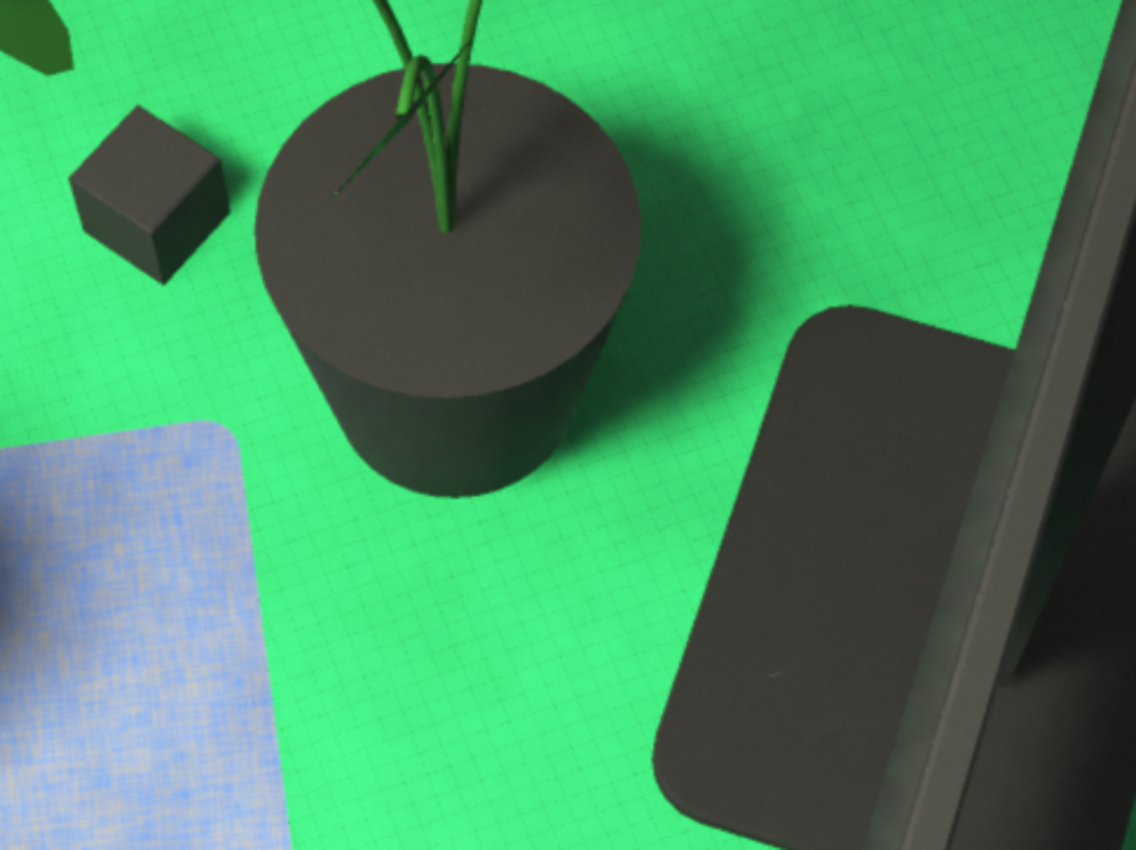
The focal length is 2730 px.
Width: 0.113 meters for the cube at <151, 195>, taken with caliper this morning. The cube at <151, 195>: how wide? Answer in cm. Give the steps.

Actual size = 11.3 cm (as stated)
No estimate is needed, so the answer is 11.3 cm.
